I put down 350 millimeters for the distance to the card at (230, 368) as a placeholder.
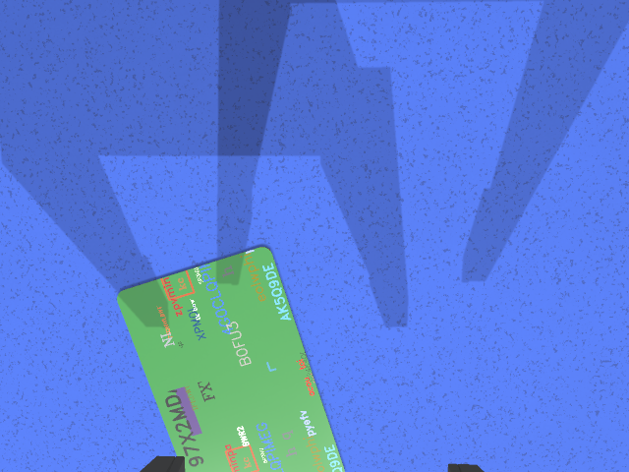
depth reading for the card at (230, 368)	170 millimeters
